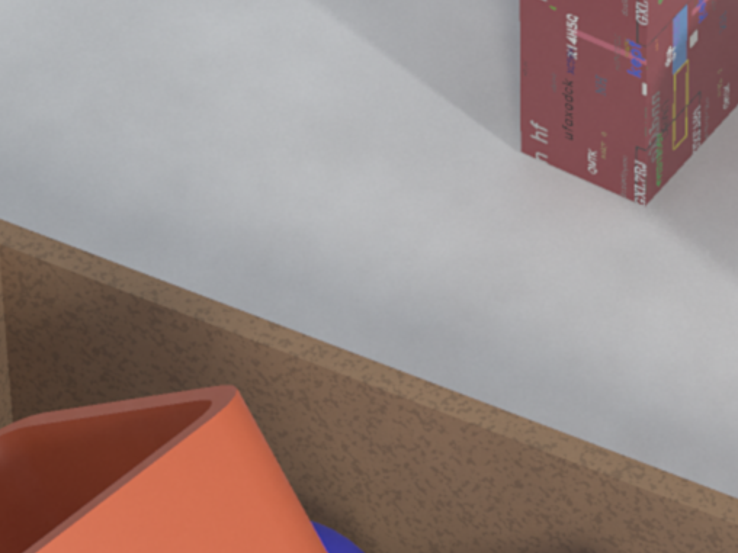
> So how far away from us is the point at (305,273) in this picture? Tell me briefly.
Close to 1.91 meters.
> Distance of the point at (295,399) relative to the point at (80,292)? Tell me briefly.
Straight line: 0.06 meters.
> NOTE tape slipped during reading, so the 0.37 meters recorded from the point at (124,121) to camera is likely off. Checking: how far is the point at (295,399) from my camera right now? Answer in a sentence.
That's 1.79 meters.
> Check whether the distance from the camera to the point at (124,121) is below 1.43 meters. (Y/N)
N
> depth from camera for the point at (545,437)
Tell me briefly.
About 1.76 meters.
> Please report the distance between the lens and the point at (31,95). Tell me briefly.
Somewhere near 1.96 meters.
